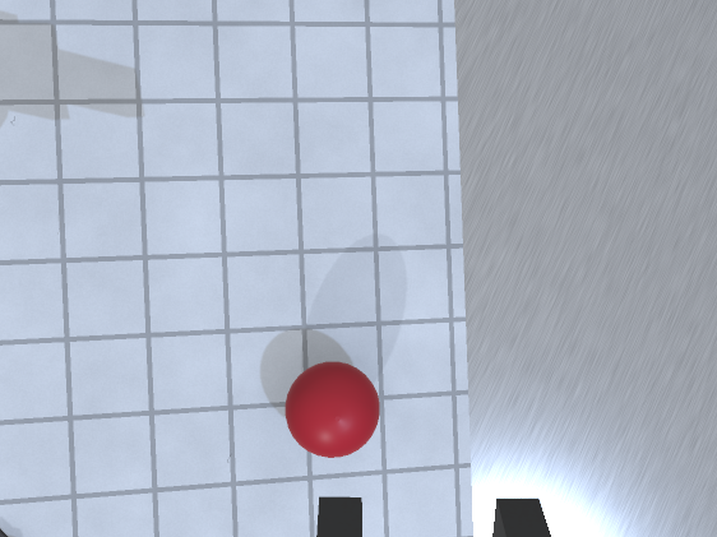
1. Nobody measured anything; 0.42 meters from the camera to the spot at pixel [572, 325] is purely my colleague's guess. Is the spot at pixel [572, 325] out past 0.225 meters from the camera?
Yes
